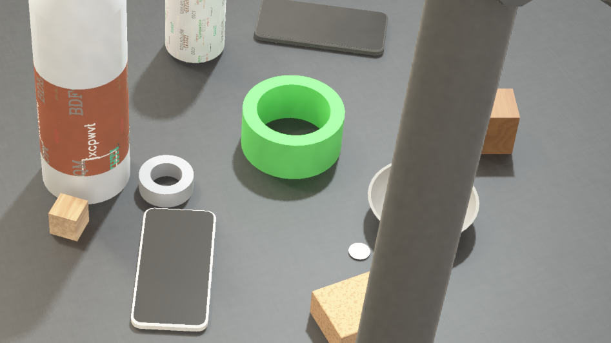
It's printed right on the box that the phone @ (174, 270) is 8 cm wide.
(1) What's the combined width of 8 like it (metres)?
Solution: It works out to 0.64 m.
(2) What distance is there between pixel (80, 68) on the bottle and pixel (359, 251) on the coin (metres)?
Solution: It comes to 0.37 m.
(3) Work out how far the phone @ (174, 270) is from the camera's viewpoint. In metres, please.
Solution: 1.63 m.
